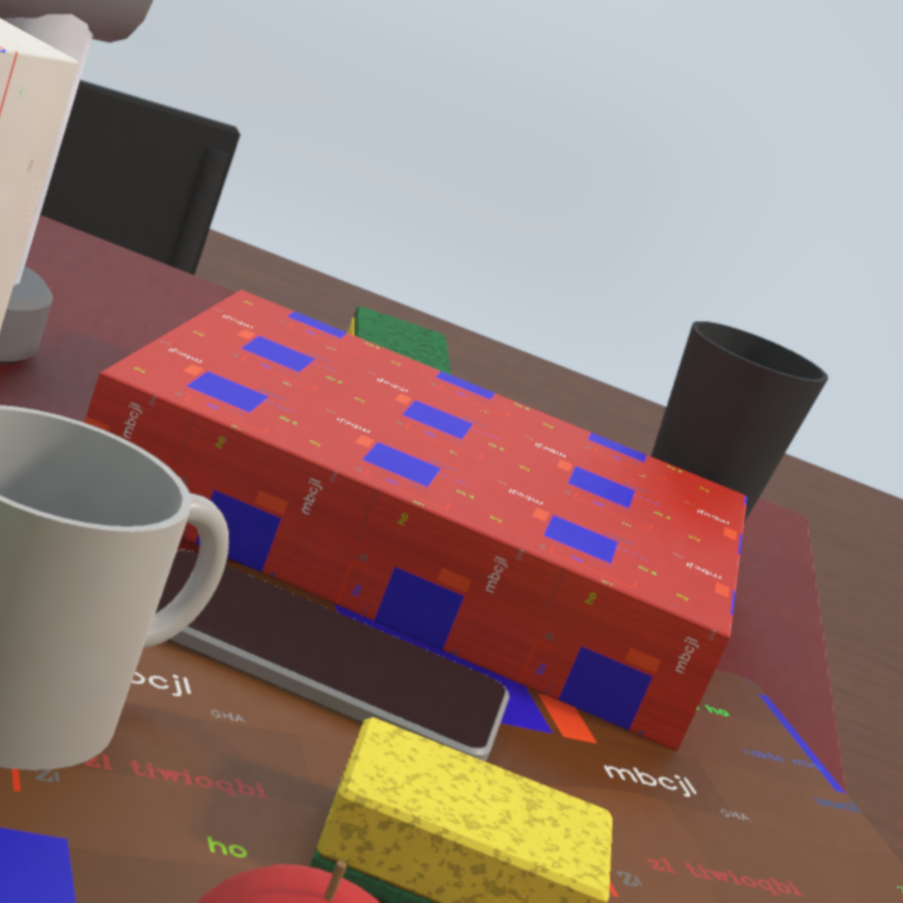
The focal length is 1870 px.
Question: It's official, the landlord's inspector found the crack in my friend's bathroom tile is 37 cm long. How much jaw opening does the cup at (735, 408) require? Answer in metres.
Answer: 0.066 m

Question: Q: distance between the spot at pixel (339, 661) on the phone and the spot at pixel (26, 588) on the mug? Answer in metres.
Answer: 0.184 m

